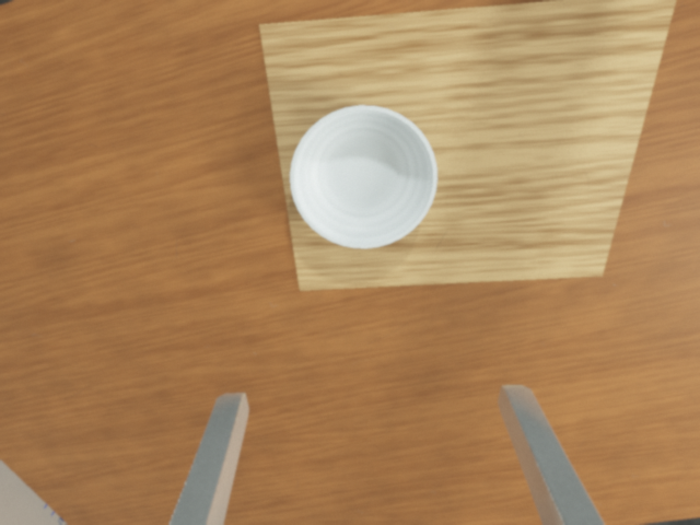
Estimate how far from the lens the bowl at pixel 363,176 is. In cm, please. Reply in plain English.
Relative to the camera, the bowl at pixel 363,176 sits at a depth of 35.4 centimetres.
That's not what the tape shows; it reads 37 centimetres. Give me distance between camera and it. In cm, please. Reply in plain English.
The bowl at pixel 363,176 sits 37 centimetres from the camera.
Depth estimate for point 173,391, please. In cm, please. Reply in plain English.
The distance from the camera to point 173,391 is 51.4 centimetres.
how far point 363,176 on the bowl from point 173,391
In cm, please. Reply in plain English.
The distance from point 363,176 on the bowl to point 173,391 is 36.3 centimetres.
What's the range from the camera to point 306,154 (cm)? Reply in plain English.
The camera sees point 306,154 at a depth of 34.7 centimetres.
